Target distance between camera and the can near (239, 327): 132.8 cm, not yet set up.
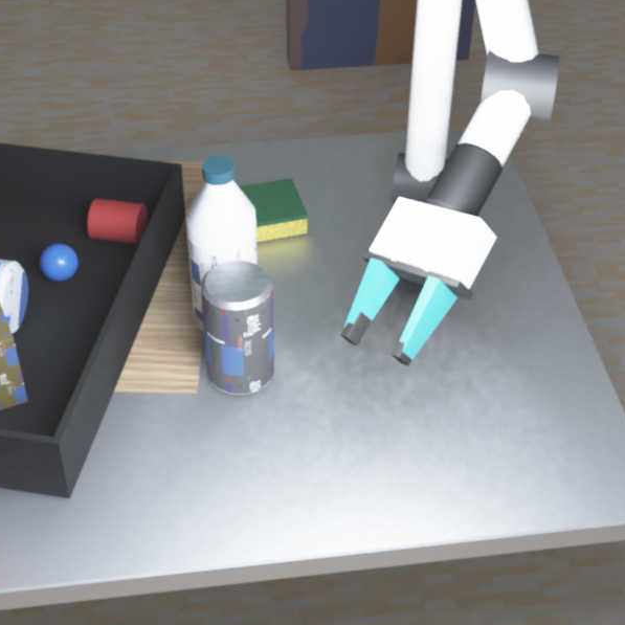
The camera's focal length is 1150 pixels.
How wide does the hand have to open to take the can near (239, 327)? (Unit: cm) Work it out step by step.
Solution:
Depth ≈ 106.0 cm
Opposite edges: (204, 328), (272, 327)
Span in the image = √((272 − 204)² + (328 − 327)²) = 68 px
Physical span = depth × span in the image / focal length = 106.0 × 68 / 1150 = 6.3 cm
